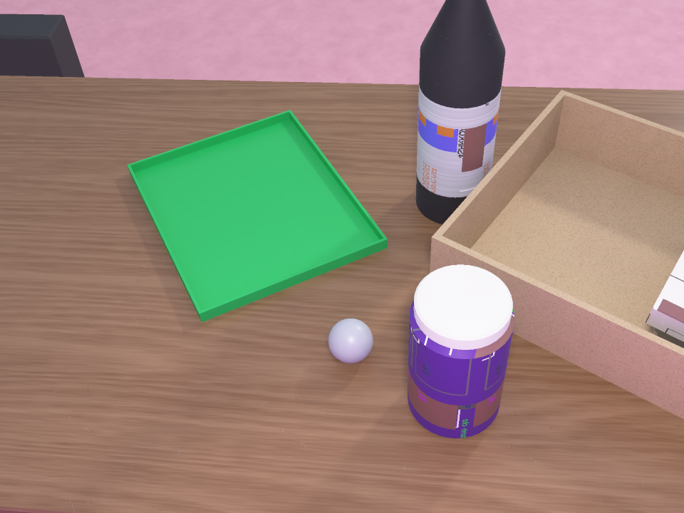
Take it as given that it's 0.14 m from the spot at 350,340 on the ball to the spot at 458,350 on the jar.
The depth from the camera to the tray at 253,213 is 0.865 m.
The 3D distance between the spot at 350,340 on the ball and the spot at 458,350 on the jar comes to 0.14 m.
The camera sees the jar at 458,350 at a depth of 0.589 m.
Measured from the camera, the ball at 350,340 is 0.706 m away.
